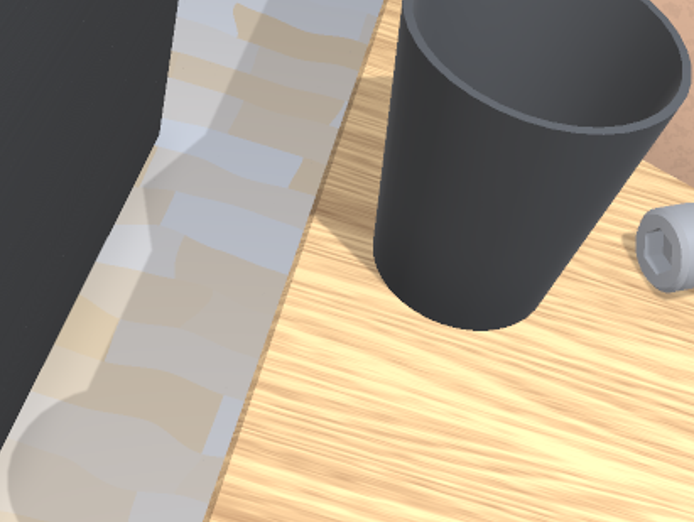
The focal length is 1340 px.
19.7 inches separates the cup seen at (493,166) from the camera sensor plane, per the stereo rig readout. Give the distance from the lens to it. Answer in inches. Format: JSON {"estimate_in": 19.7}
